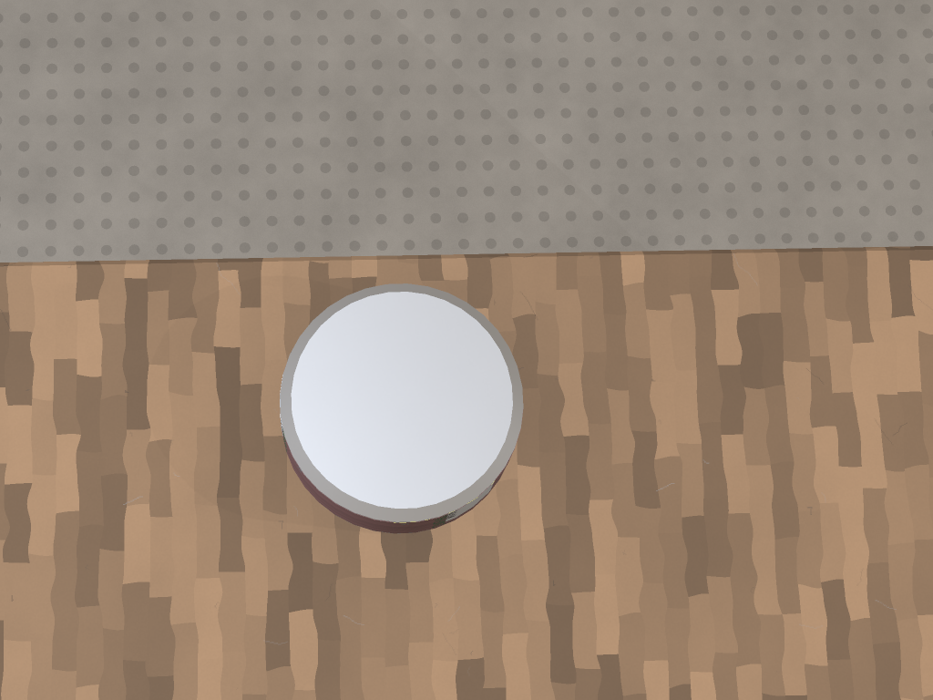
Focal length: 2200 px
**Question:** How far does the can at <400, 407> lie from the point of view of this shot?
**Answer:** Depth: 763 mm.

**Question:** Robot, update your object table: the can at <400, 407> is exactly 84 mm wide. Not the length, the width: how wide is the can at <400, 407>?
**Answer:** 84 mm

